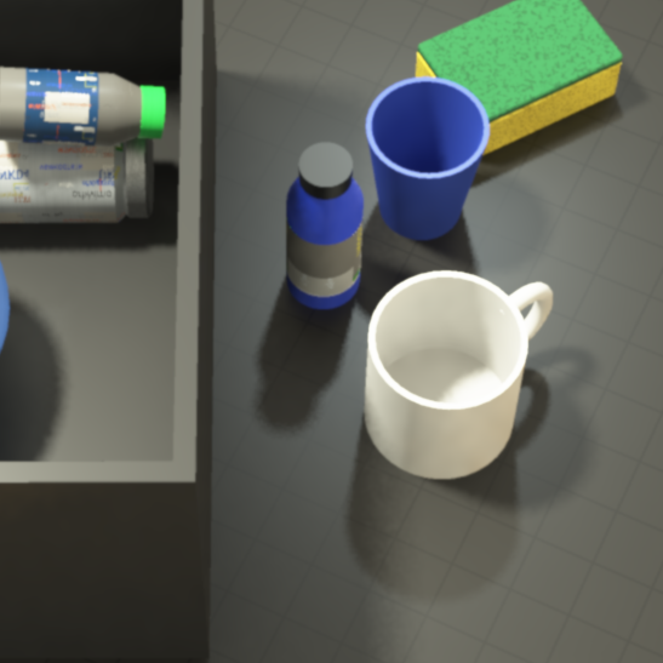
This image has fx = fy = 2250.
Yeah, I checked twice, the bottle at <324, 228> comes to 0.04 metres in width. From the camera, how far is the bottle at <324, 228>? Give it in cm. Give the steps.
Actual size = 4.0 cm, as given
Endpoints: (286, 225), (361, 225)
Size in pixels = 361 - 286 = 75 px
Depth = focal length × actual size / size in pixels = 2250 × 4.0 / 75 = 120.0 cm
